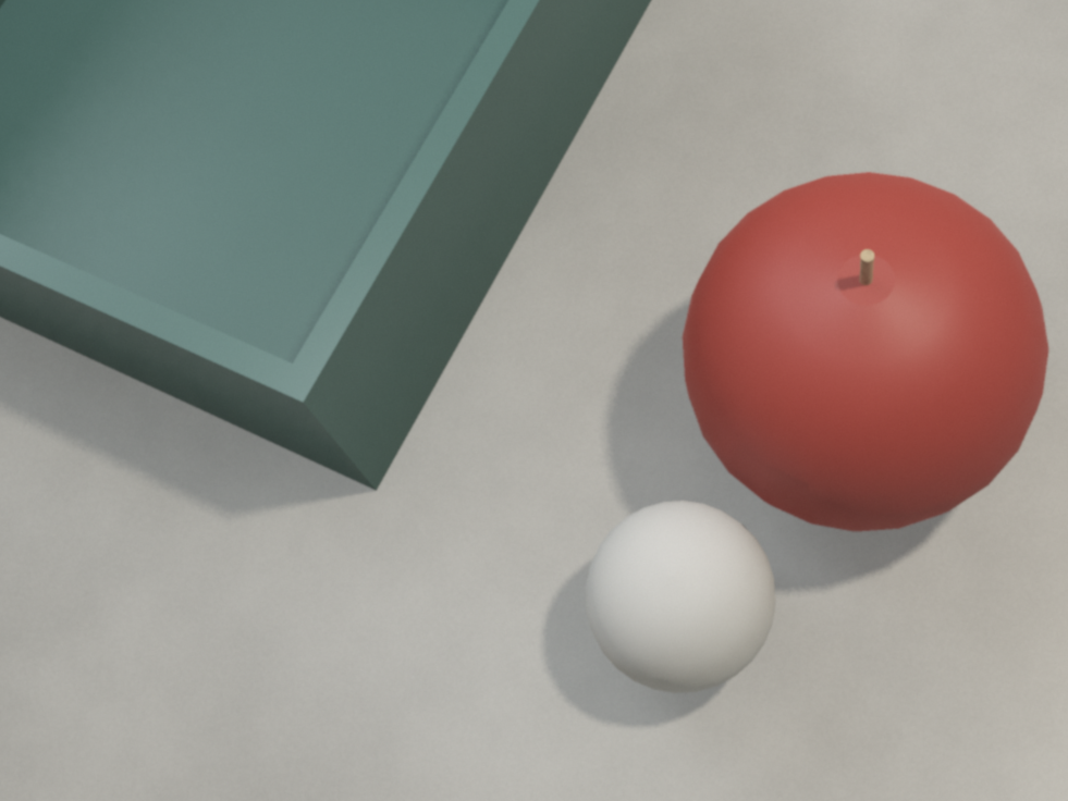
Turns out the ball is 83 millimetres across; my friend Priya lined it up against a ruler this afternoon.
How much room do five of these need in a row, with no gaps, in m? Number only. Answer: 0.415
